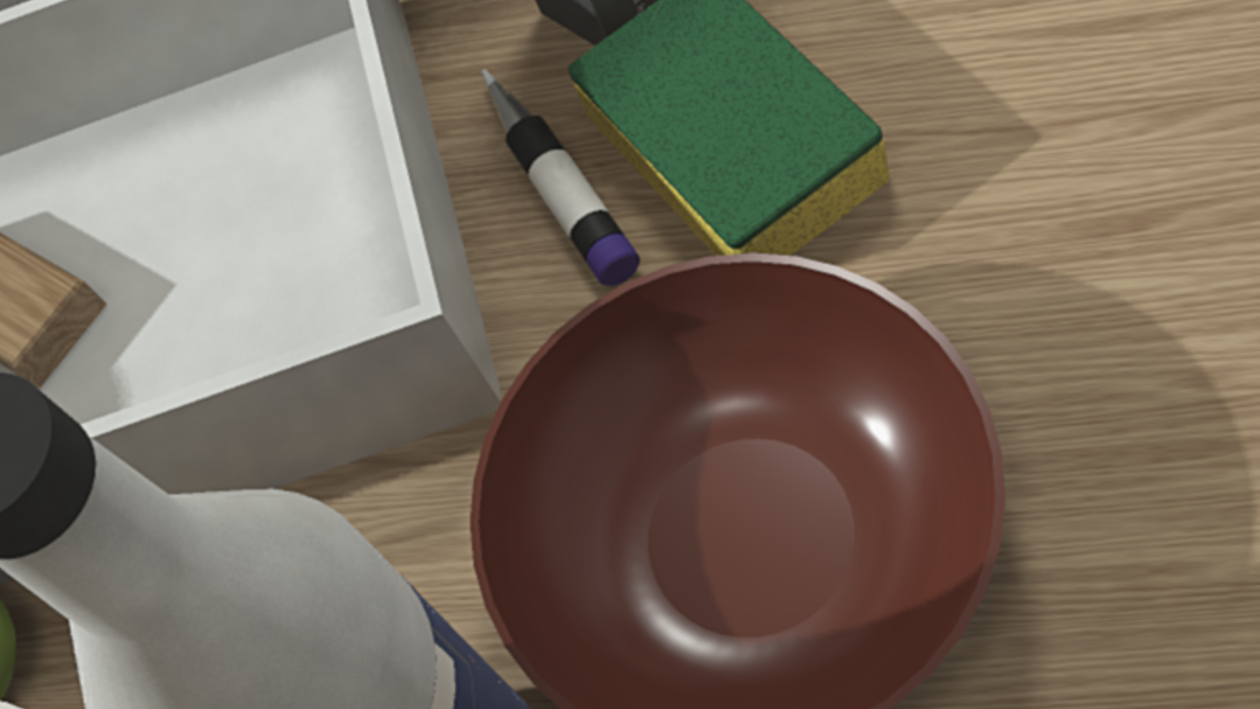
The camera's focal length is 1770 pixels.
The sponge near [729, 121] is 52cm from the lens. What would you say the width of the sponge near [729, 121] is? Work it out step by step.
Depth ≈ 52.0 cm (as stated)
Edges: (655, 190), (803, 54)
Apparent span = √((803 − 655)² + (190 − 54)²) = 201 px
Real span = depth × apparent span / focal length = 52.0 × 201 / 1770 = 5.9 cm
